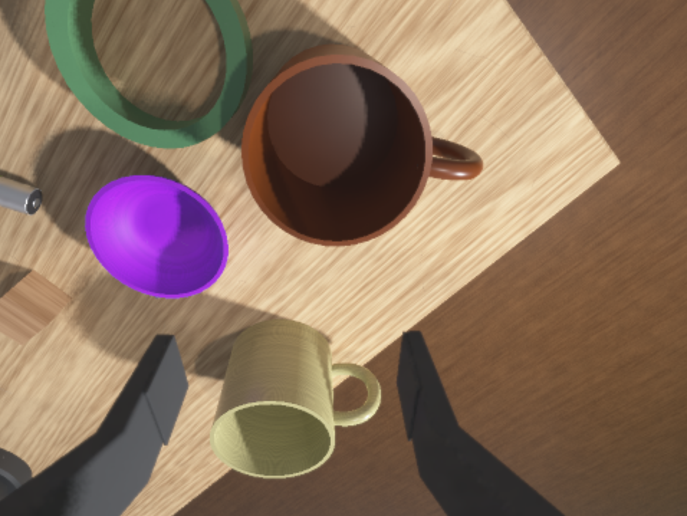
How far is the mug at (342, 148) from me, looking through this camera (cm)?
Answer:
25.2 centimetres
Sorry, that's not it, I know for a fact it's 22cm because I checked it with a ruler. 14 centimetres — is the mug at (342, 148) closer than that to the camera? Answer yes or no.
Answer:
no
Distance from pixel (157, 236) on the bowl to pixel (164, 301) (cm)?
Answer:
5.2 centimetres
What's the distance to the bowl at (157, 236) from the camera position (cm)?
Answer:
24 centimetres
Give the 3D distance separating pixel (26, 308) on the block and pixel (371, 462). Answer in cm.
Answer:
169.5 centimetres
